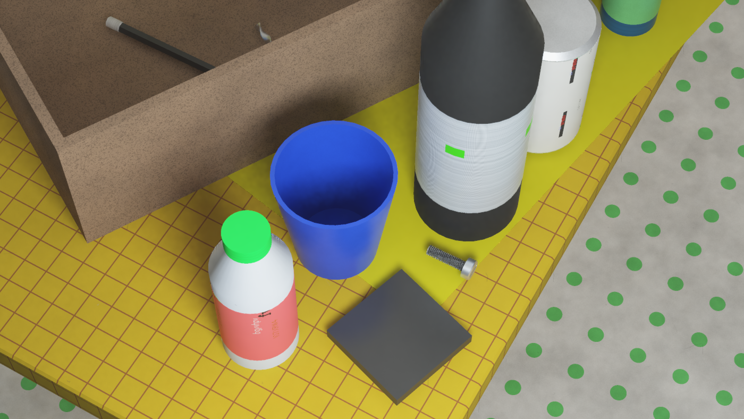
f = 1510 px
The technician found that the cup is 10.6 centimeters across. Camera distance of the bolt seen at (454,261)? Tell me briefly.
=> 138.6 centimeters from the camera.
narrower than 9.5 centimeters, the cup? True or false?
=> False
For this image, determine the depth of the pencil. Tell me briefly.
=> Depth: 150.9 centimeters.
